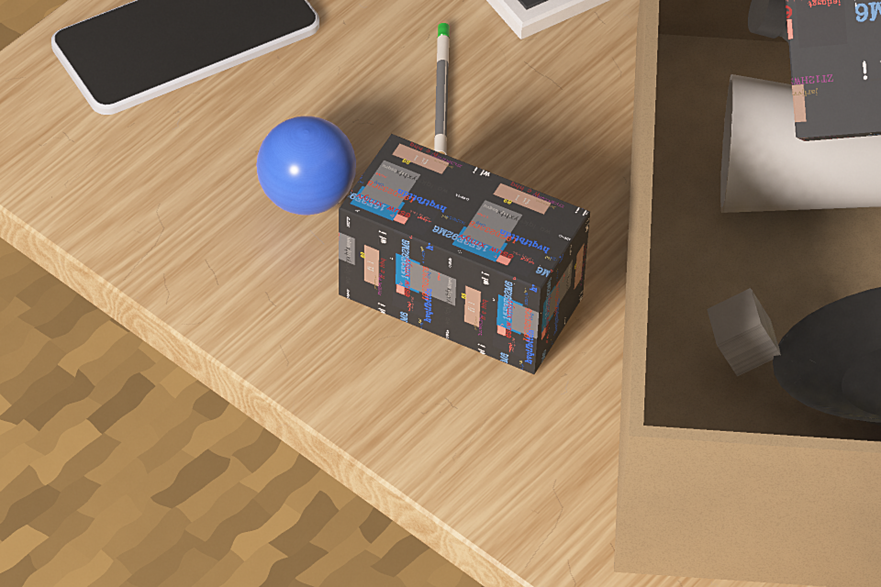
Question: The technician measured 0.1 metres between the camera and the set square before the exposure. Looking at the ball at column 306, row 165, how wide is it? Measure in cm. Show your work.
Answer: Depth ~ 183.4 cm
Endpoints: (271, 199), (341, 130)
Apparent size = sqrt((341 - 271)**2 + (199 - 130)**2) = 98 px
Focal length ~ 3240 px
Physical size = depth * apparent size / focal length = 183.4 * 98 / 3240 = 5.5 cm
